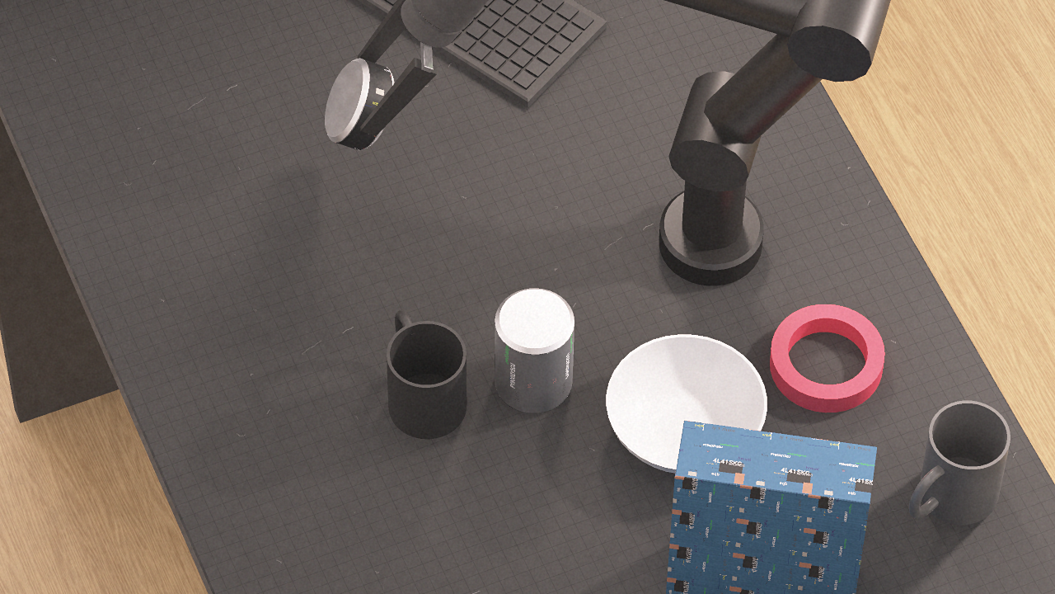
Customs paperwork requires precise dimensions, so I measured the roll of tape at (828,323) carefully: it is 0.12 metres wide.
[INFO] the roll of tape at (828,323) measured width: 0.12 metres
